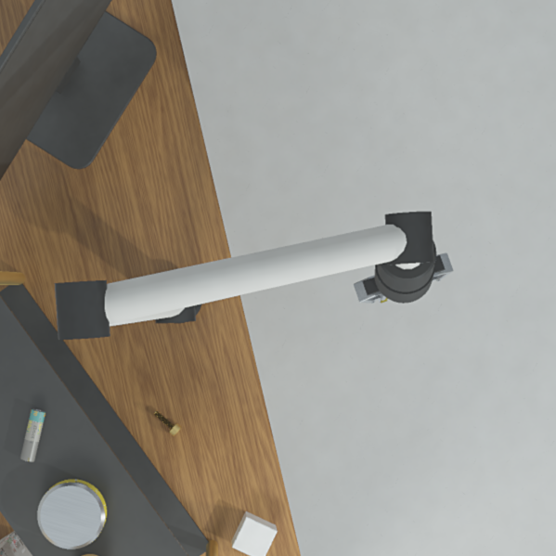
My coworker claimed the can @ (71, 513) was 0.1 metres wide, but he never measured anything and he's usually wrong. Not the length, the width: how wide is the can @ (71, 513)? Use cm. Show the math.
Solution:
Depth ≈ 163.1 cm
Endpoints: (42, 499), (101, 528)
Size in the image = √((101 − 42)² + (528 − 499)²) = 66 px
Focal length ≈ 1300 px
True size = depth × size in the image ÷ focal length = 163.1 × 66 ÷ 1300 = 8.3 cm
